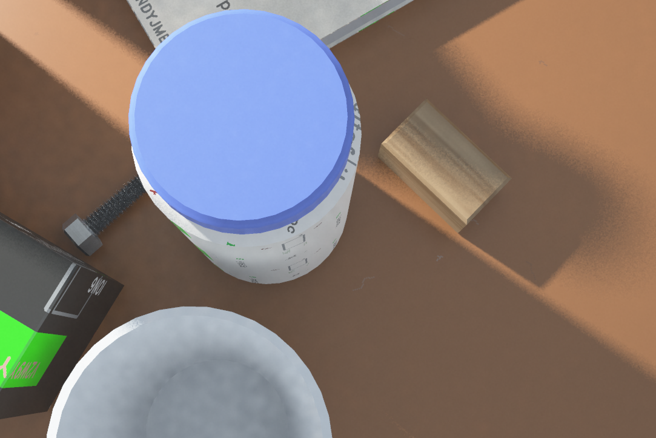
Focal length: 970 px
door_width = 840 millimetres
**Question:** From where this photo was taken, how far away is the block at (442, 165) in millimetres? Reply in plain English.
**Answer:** That's 390 millimetres.

